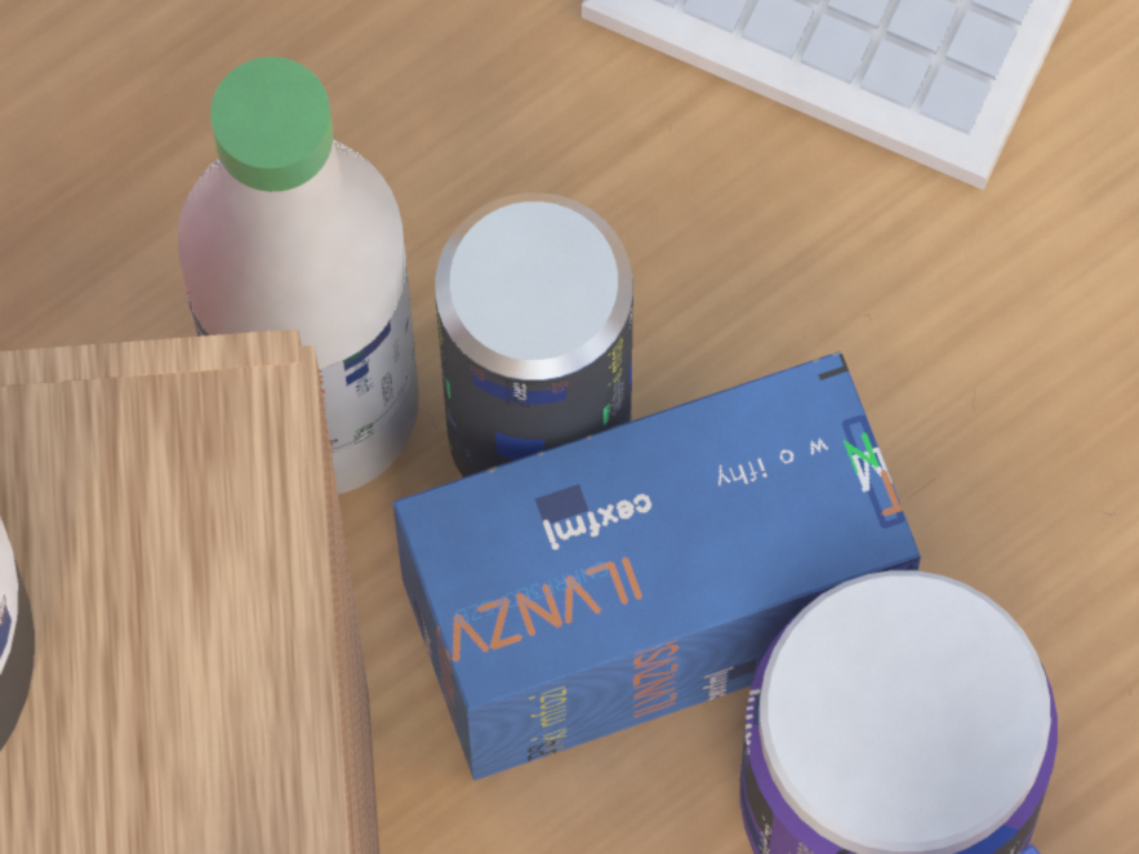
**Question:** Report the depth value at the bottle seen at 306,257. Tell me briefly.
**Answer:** The camera is 1.44 m from the bottle seen at 306,257.

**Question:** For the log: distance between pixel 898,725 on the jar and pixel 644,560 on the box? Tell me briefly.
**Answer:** Roughly 0.09 m.

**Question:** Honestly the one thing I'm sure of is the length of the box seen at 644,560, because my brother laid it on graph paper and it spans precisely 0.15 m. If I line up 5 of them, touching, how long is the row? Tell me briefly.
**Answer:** Going by the figure you gave, it's 0.75 m.

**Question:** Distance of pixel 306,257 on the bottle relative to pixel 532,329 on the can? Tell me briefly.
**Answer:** 0.07 m

